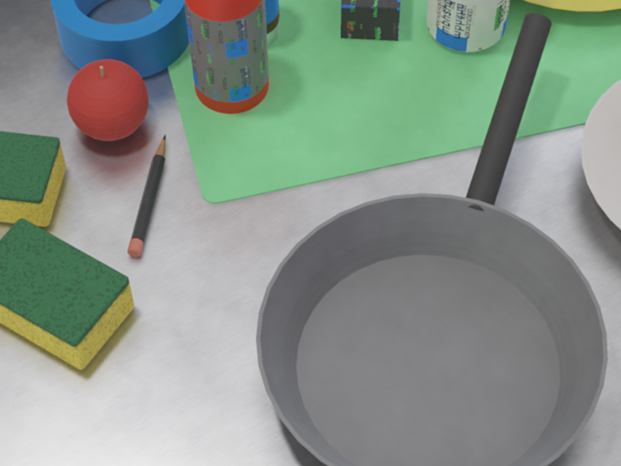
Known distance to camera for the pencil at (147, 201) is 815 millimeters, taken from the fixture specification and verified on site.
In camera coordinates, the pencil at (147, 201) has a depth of 815 millimeters.
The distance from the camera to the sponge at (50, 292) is 756 millimeters.
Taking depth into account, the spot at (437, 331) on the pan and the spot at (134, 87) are 220 millimeters apart.
